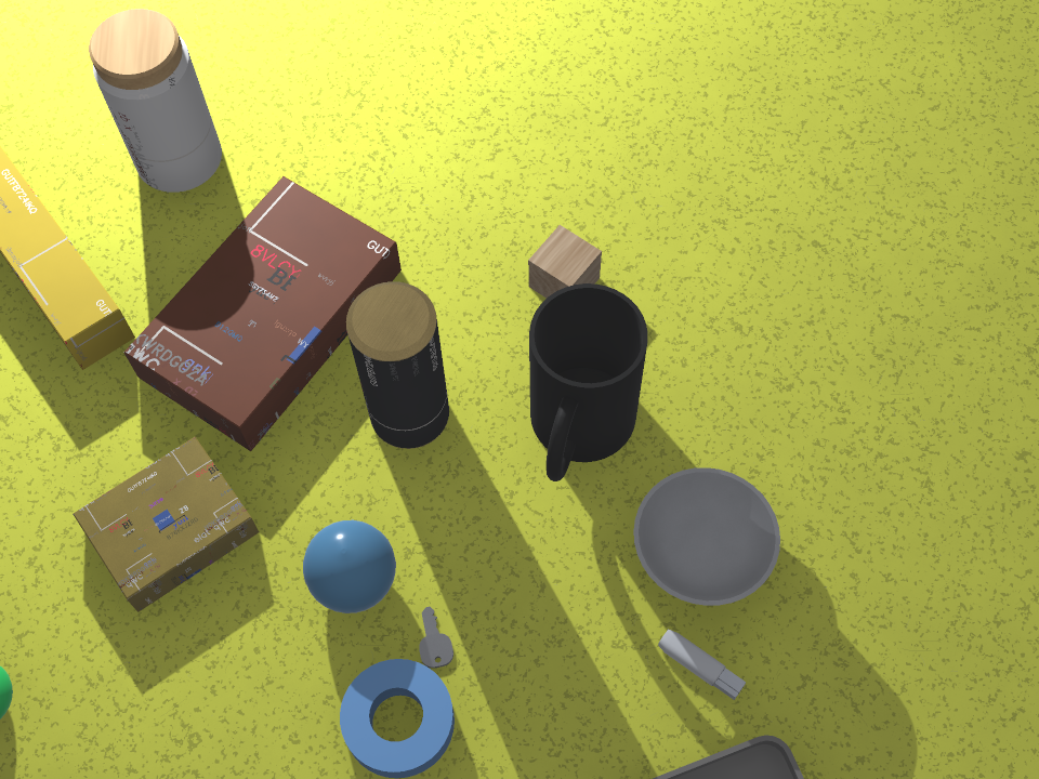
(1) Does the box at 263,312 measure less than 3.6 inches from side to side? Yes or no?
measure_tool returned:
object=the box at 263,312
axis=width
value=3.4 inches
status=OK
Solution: yes
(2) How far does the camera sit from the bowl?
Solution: Depth: 28.2 inches.
